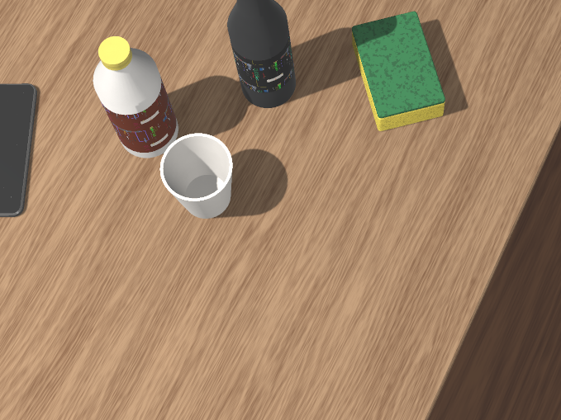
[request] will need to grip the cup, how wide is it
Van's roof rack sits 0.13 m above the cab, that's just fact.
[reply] 0.081 m.
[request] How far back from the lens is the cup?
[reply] 1.26 m.
